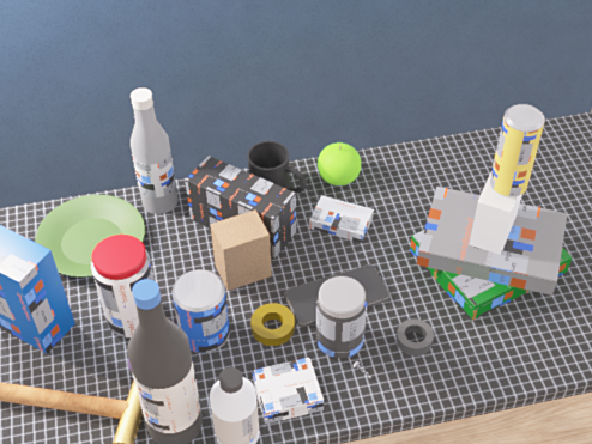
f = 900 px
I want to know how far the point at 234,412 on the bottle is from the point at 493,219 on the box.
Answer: 46.7 centimetres.
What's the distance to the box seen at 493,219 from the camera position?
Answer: 129.8 centimetres.
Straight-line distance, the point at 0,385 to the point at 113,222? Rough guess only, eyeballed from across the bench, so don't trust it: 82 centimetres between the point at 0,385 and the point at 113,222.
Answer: 34.6 centimetres.
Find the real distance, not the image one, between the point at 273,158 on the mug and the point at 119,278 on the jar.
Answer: 40.7 centimetres.
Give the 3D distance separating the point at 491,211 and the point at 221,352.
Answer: 44.1 centimetres.
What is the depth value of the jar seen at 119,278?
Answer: 122.8 centimetres.
